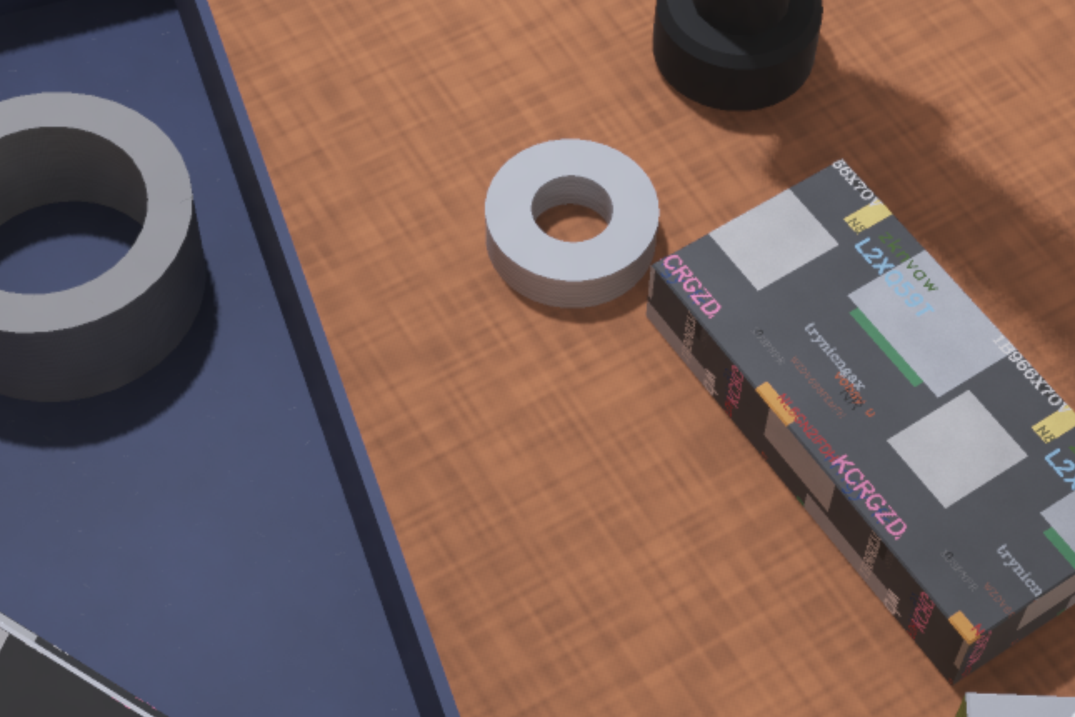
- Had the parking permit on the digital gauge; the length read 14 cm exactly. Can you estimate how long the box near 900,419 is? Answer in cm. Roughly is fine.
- 19 cm.
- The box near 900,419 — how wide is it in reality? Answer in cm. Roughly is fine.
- 10 cm.
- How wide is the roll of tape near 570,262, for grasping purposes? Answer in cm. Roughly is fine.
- 7 cm.
